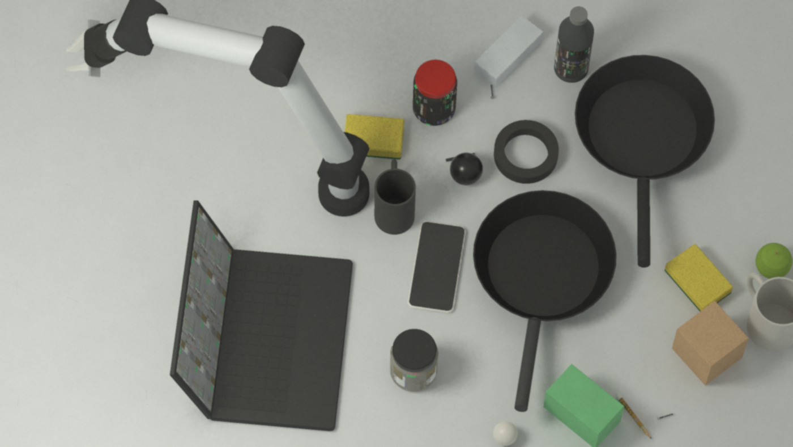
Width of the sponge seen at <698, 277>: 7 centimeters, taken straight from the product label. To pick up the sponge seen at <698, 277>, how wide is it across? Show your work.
Actual size = 7.0 cm (your figure)
There's nothing to calculate: the width is 7.0 cm.
